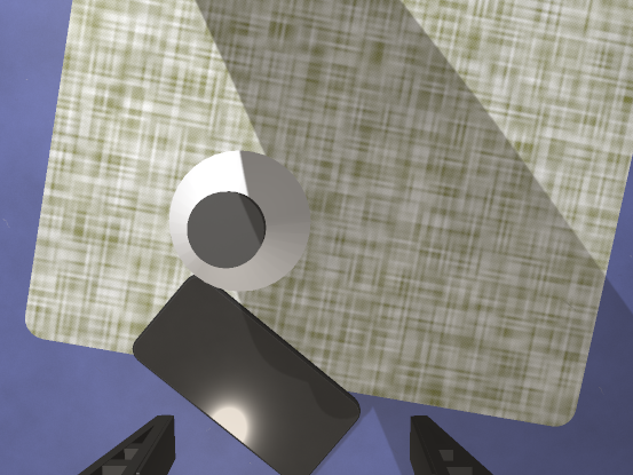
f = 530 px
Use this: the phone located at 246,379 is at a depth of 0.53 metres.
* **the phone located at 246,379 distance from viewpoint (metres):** 0.53
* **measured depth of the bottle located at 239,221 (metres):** 0.286
